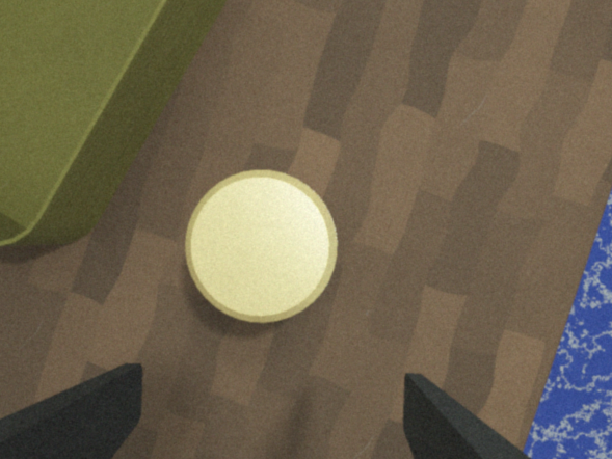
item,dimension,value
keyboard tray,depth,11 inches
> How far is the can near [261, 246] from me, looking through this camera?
8.5 inches
